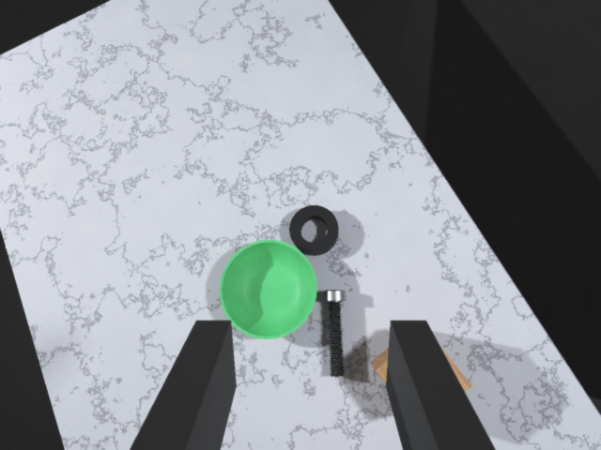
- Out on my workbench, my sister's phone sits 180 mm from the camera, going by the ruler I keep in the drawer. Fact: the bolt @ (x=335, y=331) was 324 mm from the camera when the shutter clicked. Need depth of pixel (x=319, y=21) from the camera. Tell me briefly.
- It's 413 mm away.
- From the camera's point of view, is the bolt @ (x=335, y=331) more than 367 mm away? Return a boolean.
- false
